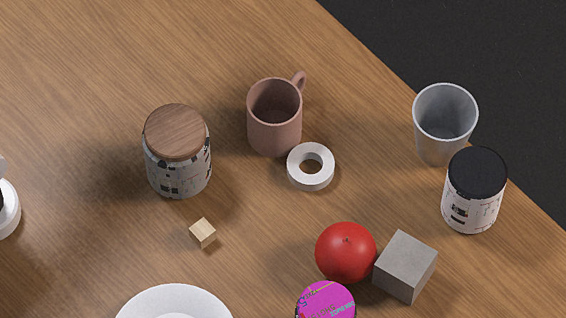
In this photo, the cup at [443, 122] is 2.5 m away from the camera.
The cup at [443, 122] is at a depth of 2.5 m.
